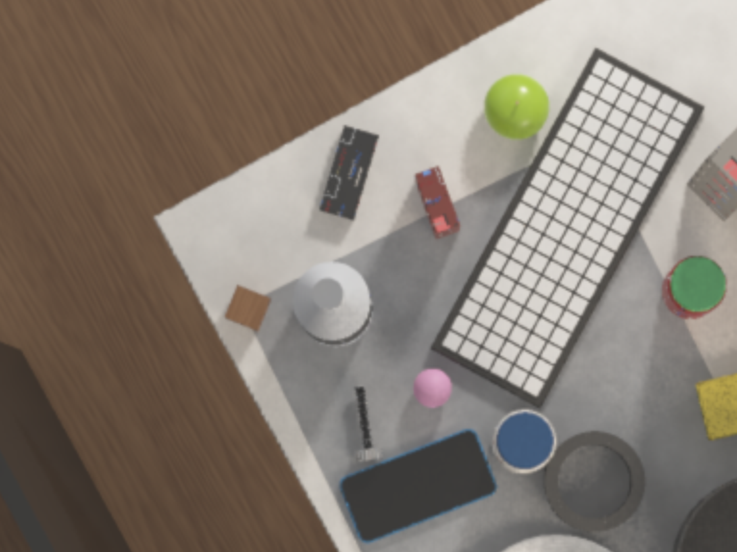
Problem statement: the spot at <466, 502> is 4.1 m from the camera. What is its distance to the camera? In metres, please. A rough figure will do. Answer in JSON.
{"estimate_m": 4.1}
